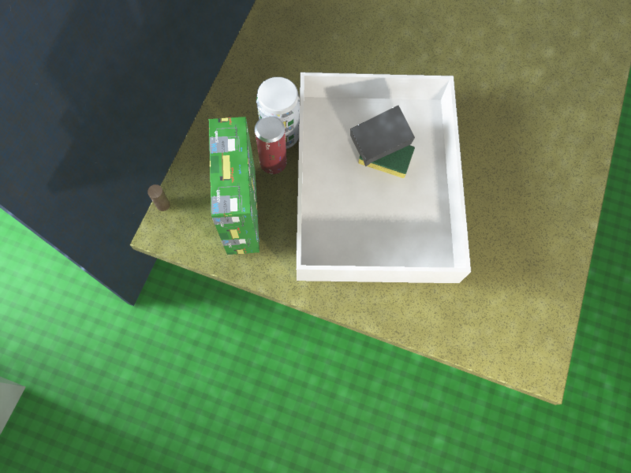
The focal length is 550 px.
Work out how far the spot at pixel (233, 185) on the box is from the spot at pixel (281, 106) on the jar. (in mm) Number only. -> 200
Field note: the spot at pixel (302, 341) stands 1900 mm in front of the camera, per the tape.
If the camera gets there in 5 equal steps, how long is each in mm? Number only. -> 380
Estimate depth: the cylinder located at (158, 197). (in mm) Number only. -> 1001
